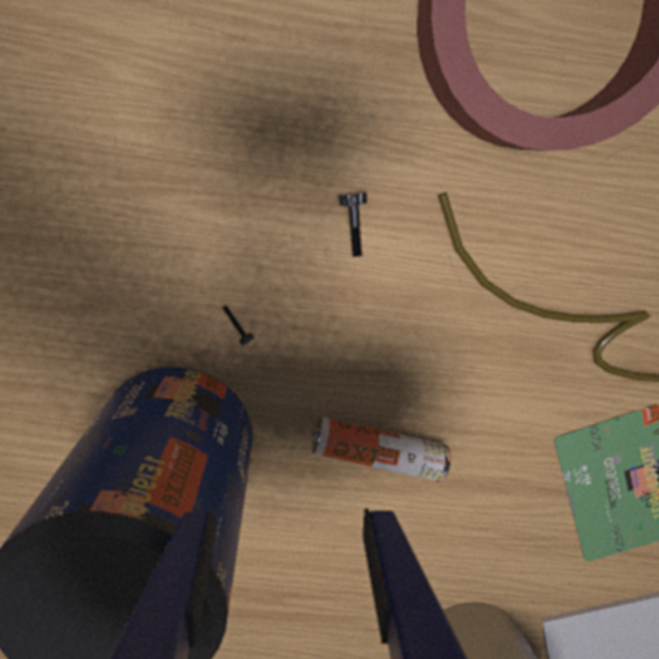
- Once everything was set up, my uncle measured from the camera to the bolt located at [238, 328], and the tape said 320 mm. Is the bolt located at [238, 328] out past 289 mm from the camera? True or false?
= true
